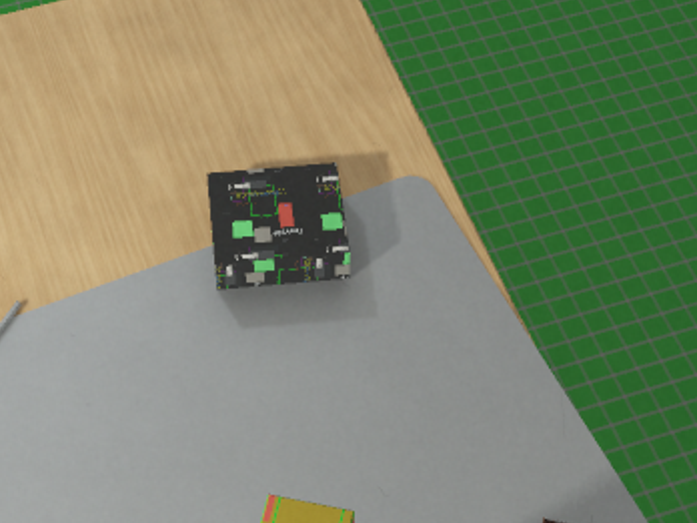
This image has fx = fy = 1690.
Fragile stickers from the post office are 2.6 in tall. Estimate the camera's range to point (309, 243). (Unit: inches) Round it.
40 in.
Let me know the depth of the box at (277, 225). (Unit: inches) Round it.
40 in.
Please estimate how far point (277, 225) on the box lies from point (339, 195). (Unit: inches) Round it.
2 in.
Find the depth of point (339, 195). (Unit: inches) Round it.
41 in.
